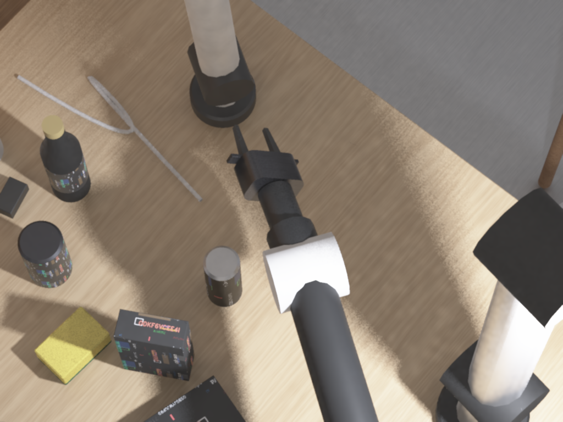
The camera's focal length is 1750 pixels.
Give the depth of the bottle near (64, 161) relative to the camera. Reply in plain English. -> The depth of the bottle near (64, 161) is 2.53 metres.
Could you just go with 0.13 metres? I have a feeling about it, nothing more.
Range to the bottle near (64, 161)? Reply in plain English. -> The bottle near (64, 161) has a depth from the camera of 2.53 metres.
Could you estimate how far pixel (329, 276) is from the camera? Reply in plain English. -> Along the camera's viewing axis, pixel (329, 276) is 2.3 metres out.
